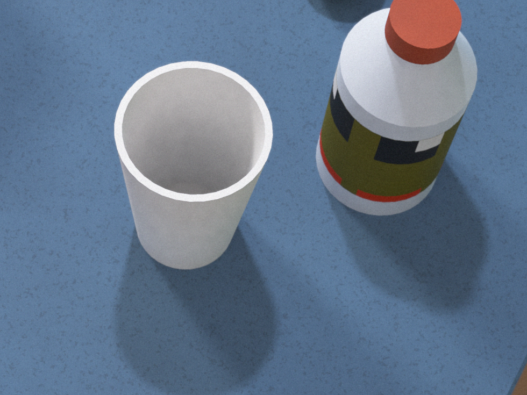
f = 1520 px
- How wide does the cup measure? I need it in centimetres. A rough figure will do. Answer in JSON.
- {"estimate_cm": 6}
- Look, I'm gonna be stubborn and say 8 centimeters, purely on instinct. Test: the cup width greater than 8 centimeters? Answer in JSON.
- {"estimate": false}
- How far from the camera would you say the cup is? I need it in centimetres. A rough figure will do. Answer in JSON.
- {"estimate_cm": 70}
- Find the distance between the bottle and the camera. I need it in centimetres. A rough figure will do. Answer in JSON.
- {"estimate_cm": 64}
